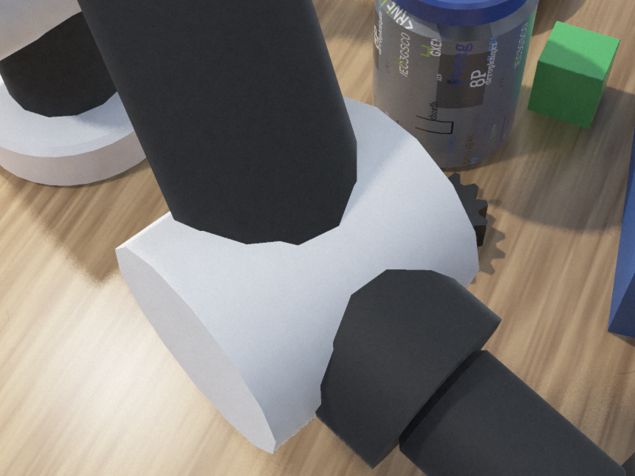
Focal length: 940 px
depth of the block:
0.537 m
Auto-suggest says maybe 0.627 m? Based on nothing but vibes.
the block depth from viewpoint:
0.537 m
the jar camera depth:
0.461 m
